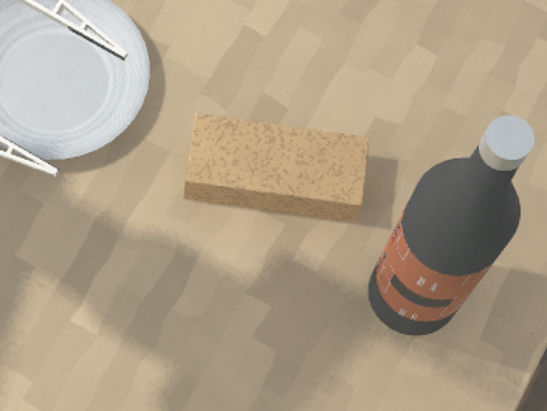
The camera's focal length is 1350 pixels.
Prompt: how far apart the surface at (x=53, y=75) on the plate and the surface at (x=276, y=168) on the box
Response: I get 218 mm.

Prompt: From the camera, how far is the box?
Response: Depth: 1111 mm.

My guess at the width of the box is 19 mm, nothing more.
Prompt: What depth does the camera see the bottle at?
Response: The camera is 919 mm from the bottle.

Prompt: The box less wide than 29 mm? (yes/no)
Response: no

